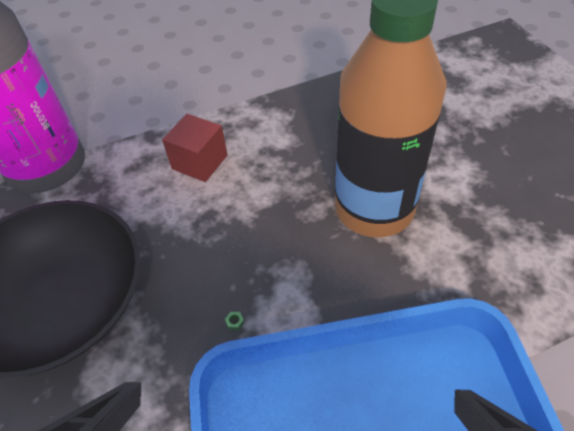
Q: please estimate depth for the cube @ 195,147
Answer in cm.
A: 35.1 centimetres
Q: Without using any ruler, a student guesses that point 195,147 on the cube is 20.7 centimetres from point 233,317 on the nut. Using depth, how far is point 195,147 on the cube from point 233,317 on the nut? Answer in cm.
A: 12.2 centimetres
